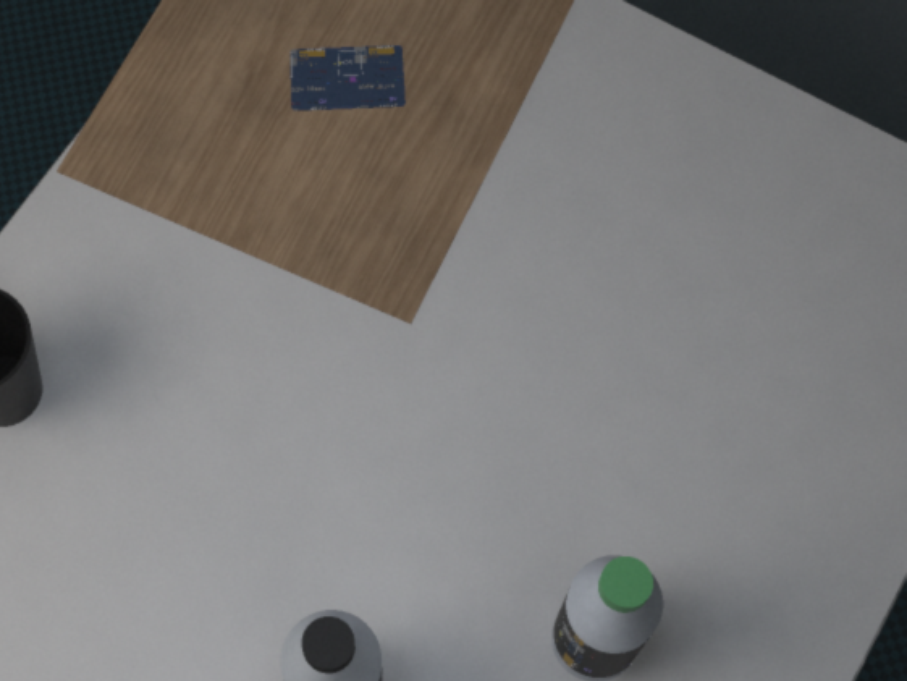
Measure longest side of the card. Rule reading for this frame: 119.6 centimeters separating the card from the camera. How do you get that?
Distance from the camera ≈ 119.6 cm (as stated)
Edge pixels: (292, 80), (403, 75)
Size in the image = √((403 - 292)² + (80 - 75)²) = 111 px
Focal length ≈ 1580 px
Real size = distance from the camera · size in the image / focal length = 119.6 · 111 / 1580 = 8.4 cm
